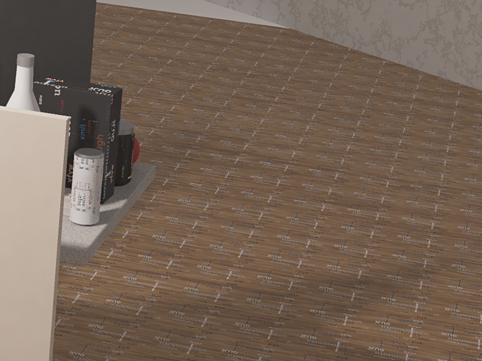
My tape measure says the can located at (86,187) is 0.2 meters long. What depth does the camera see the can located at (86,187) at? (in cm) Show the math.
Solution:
Actual size = 20.0 cm (given)
Edge pixels: (83, 226), (89, 148)
Size in the image = sqrt((89 - 83)^2 + (226 - 148)^2) = 78 px
Focal length: about 1510 px
Depth = focal length * actual size / size in the image = 1510 * 20.0 / 78 = 387.2 cm
